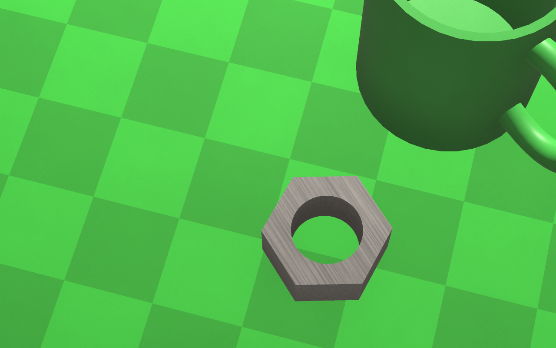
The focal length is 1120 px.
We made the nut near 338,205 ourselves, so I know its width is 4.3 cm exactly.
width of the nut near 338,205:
4.3 cm
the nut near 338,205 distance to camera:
38.8 cm
